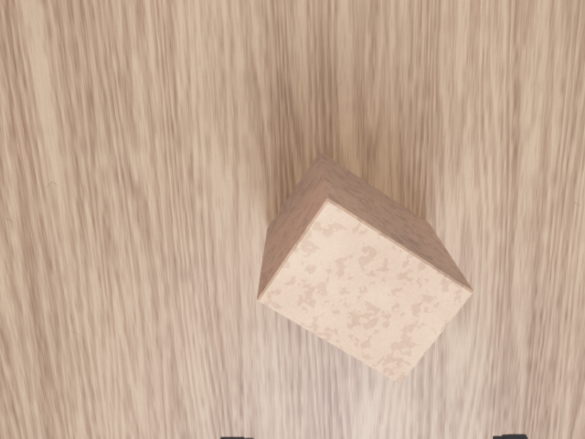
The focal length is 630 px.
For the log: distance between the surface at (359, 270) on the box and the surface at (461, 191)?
Taking depth into account, the surface at (359, 270) on the box and the surface at (461, 191) are 9.8 cm apart.
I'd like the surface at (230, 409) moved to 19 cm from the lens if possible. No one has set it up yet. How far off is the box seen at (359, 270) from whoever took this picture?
Relative to the camera, the box seen at (359, 270) sits at a depth of 21.7 cm.
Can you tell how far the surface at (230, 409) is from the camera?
The distance between the lens and the surface at (230, 409) is 32.7 cm.
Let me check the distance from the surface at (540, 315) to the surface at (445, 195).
A straight line from the surface at (540, 315) to the surface at (445, 195) would be 8.2 cm long.
